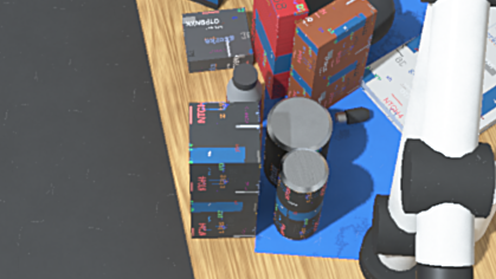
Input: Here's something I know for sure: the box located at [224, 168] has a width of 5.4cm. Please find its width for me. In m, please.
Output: 0.054 m
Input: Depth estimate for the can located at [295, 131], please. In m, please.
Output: 0.905 m
